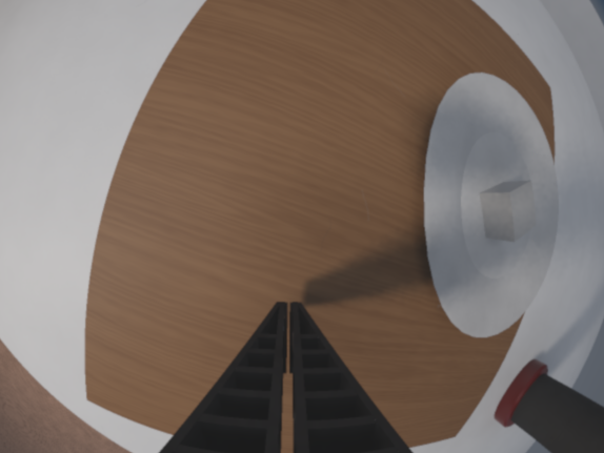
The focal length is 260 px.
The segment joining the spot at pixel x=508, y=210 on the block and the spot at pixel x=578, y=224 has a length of 26 cm.
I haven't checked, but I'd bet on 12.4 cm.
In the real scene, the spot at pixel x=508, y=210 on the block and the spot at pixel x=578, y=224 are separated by 26 cm, point to point.
